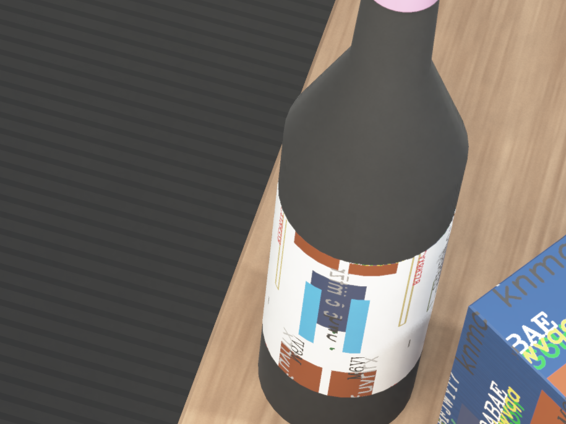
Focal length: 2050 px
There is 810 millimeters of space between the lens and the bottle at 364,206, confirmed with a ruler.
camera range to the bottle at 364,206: 810 millimeters
